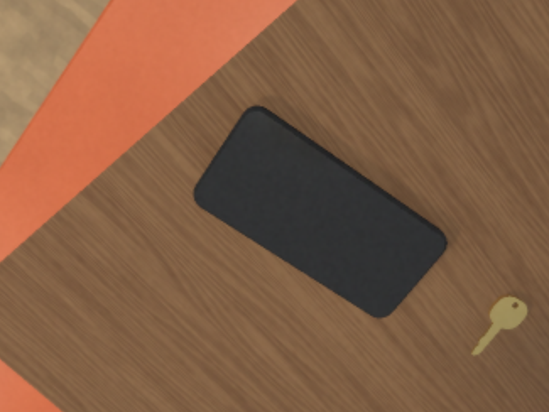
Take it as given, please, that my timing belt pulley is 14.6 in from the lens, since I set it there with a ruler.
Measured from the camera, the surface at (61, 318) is 14.3 in away.
